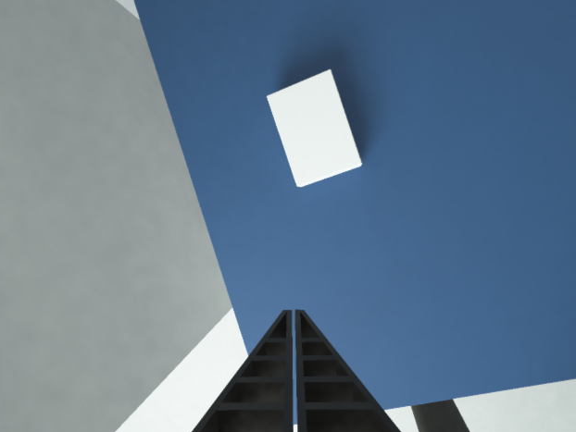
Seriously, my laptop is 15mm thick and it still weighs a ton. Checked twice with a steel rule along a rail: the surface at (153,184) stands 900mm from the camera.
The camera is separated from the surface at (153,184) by 900mm.
